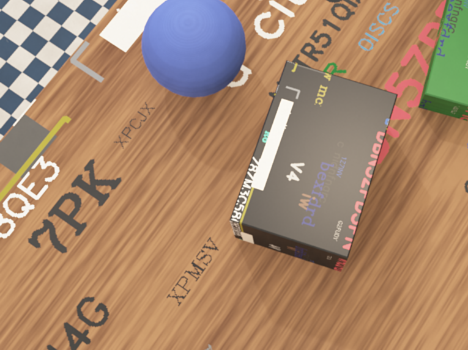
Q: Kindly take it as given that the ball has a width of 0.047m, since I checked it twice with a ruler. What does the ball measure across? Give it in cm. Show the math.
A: True span = 4.7 cm (as stated)
So the width is 4.7 cm.
